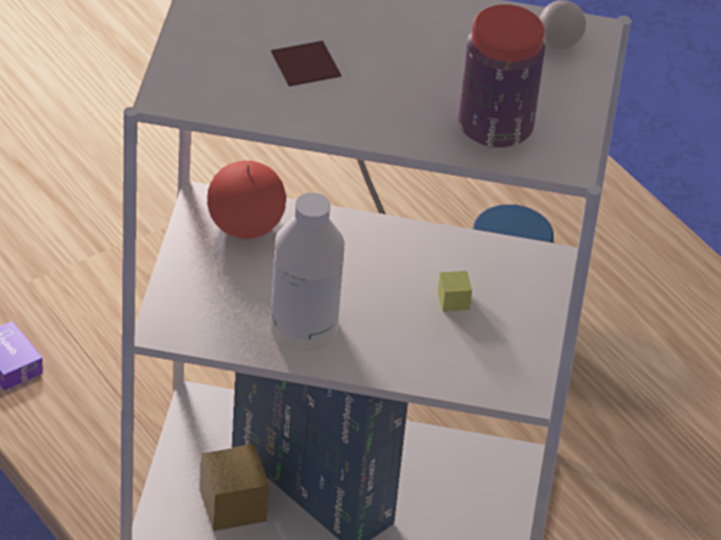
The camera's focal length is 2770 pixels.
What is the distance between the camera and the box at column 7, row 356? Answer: 2.76 meters.
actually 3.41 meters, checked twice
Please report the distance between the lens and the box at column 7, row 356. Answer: 3.41 meters.
